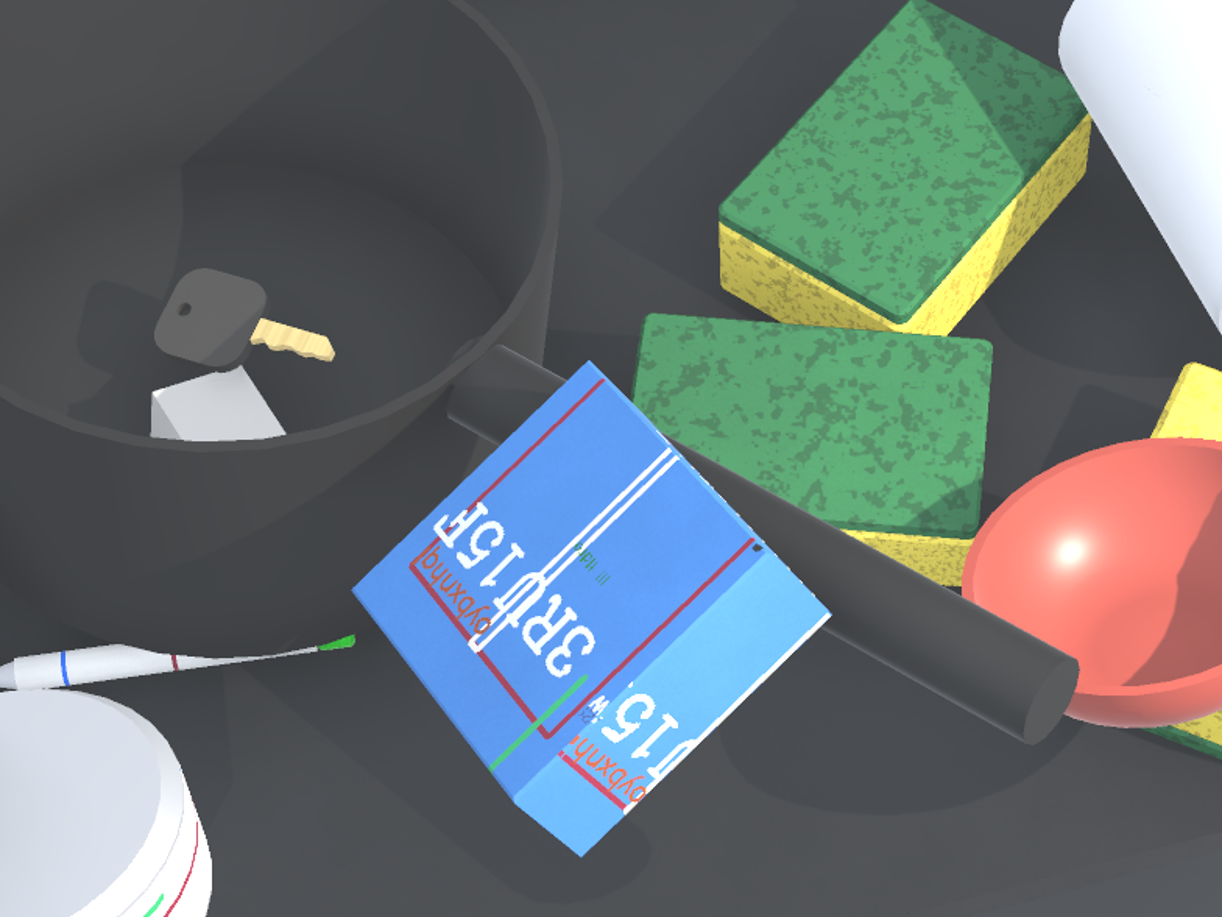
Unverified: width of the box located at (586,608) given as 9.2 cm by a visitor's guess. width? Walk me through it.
Distance from the camera ~ 74.7 cm
Endpoints: (459, 730), (710, 487)
Size in pixels = sqrt((710 - 459)**2 + (730 - 487)**2) = 349 px
Focal length ~ 3410 px
Actual size = distance from the camera * size in pixels / focal length = 74.7 * 349 / 3410 = 7.6 cm
